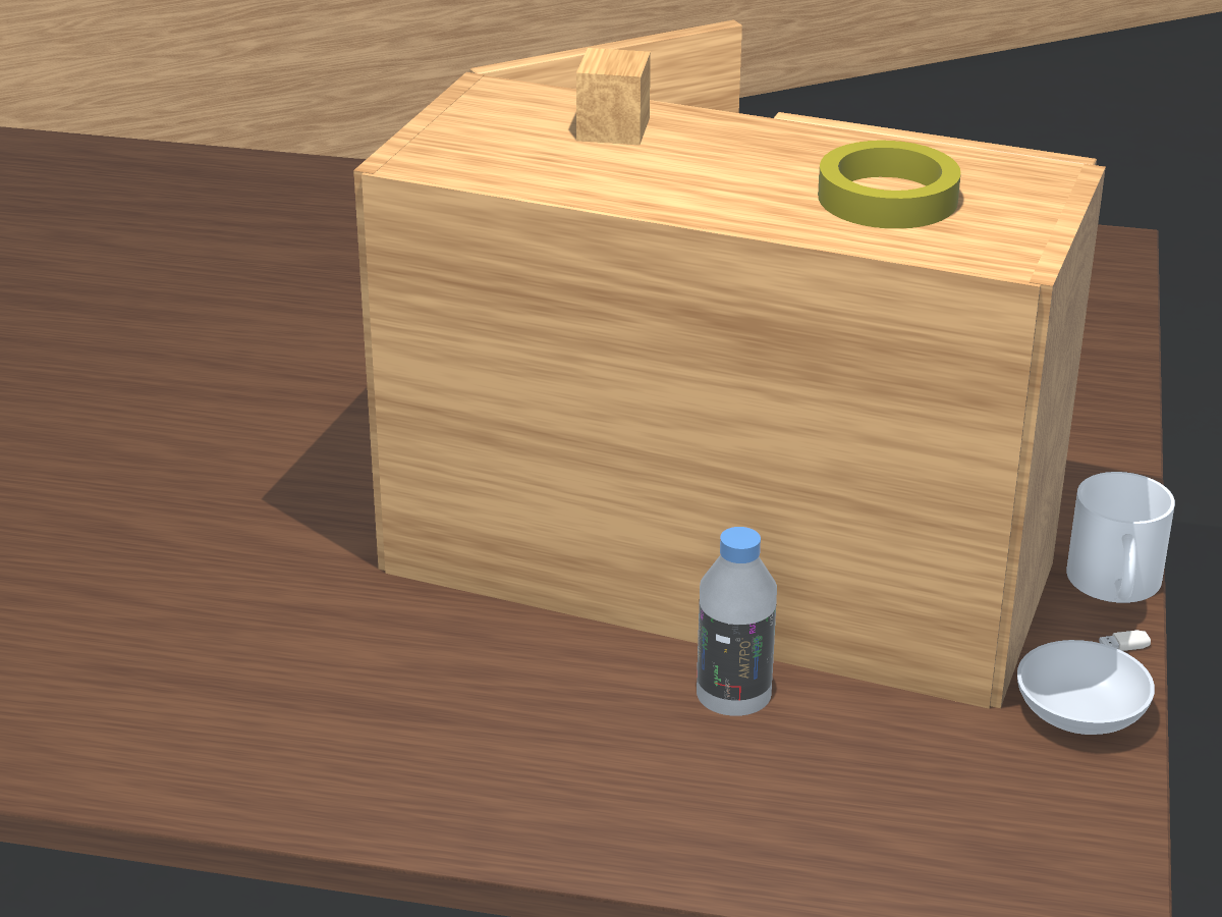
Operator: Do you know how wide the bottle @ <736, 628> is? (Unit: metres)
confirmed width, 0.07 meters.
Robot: 0.07 meters
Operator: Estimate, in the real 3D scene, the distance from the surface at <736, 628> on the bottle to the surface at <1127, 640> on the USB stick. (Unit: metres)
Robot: 0.42 meters
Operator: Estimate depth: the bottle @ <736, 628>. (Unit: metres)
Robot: 2.03 meters
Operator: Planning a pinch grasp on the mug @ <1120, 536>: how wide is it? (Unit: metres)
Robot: 0.09 meters
